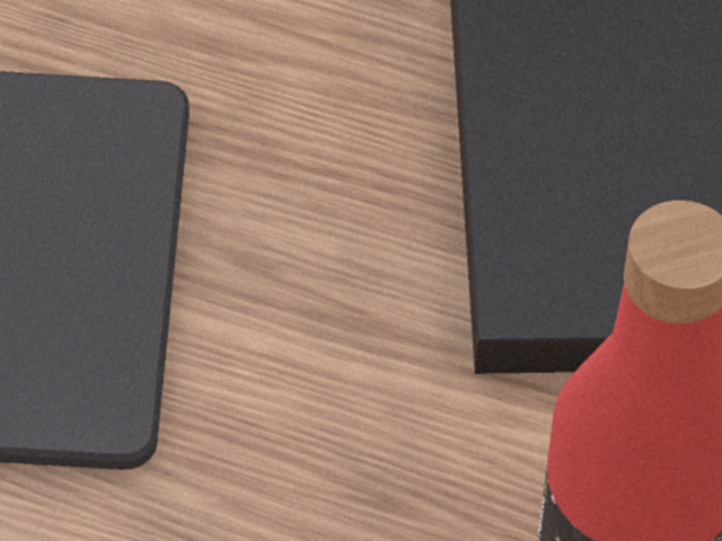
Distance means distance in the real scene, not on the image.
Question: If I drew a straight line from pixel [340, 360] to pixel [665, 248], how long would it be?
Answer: 27.3 cm

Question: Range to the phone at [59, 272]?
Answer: 139.3 cm

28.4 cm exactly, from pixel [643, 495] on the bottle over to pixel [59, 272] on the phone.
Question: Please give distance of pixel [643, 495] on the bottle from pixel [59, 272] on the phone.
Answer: 28.4 cm

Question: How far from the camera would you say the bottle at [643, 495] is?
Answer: 118.7 cm

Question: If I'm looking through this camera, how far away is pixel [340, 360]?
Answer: 138.5 cm

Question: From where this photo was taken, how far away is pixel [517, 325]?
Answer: 137.1 cm

